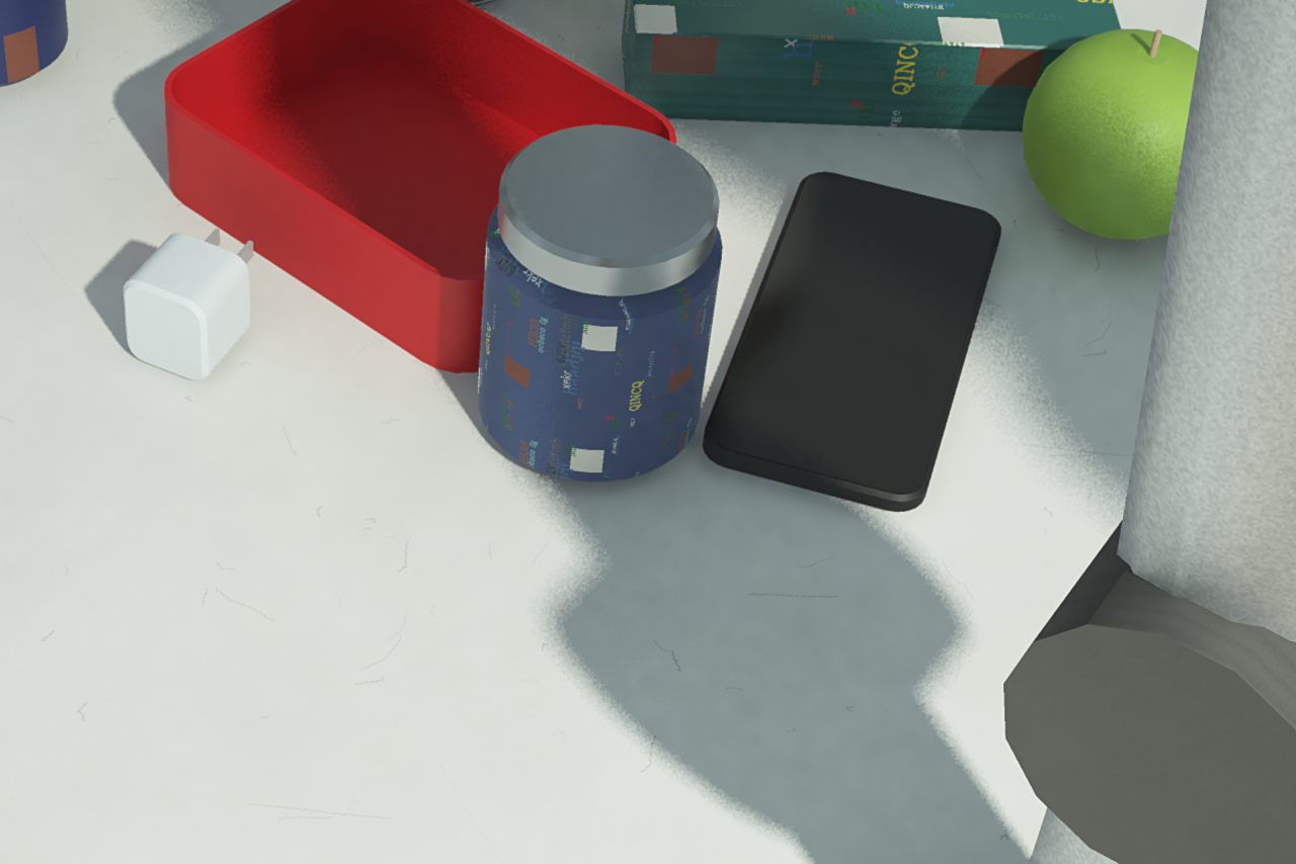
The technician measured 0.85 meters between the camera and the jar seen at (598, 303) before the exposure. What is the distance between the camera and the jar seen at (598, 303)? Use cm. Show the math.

Distance from the camera = 85.0 cm (given)
So the depth is 85.0 cm.
